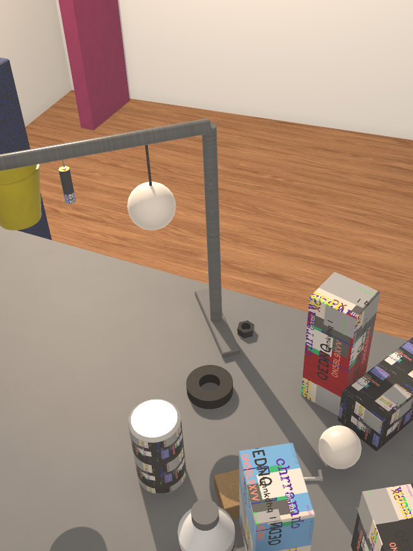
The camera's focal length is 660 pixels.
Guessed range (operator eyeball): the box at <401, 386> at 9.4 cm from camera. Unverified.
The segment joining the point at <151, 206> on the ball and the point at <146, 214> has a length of 1.4 cm.
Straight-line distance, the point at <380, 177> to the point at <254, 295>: 102.7 cm.
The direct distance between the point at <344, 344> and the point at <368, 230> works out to 198.8 cm.
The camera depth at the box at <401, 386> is 90.8 cm.
